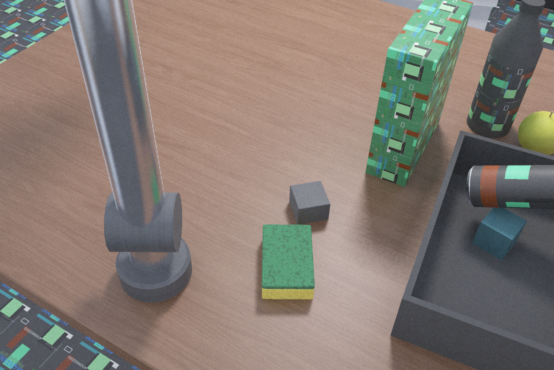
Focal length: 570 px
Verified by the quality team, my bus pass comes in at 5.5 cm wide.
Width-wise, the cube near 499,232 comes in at 4.7 cm.
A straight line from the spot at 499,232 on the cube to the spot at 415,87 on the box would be 20.5 cm long.
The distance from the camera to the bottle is 81.1 cm.
